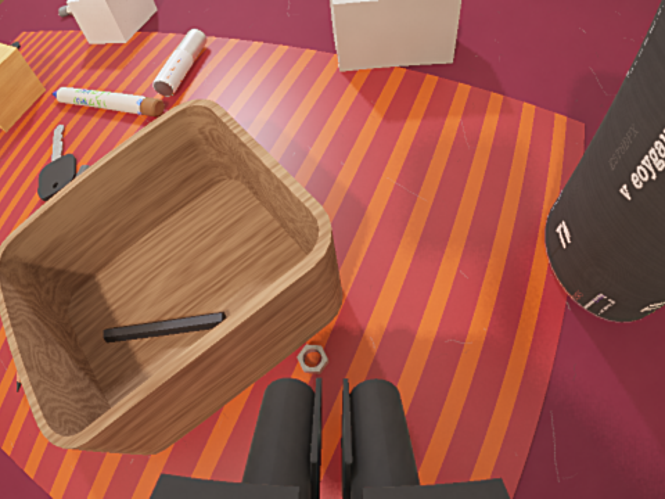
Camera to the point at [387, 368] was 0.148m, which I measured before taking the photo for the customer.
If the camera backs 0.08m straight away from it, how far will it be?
0.228m
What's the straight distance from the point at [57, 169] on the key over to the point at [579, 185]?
0.257m
